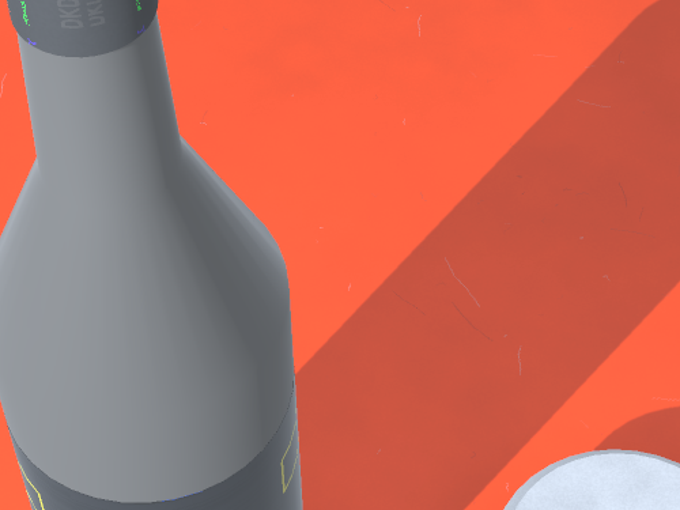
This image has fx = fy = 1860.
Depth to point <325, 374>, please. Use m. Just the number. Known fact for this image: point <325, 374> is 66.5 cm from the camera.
0.665
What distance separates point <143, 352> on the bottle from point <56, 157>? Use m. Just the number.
0.053
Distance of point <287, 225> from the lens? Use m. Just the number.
0.708
